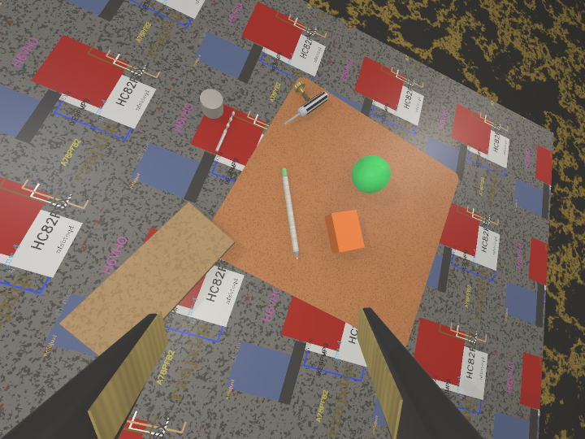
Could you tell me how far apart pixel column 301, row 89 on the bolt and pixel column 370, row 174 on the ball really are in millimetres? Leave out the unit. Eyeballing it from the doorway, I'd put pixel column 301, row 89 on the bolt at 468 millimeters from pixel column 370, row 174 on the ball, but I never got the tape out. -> 177
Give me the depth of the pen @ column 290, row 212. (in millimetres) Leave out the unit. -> 359
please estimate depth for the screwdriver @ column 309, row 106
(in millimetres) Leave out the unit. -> 392
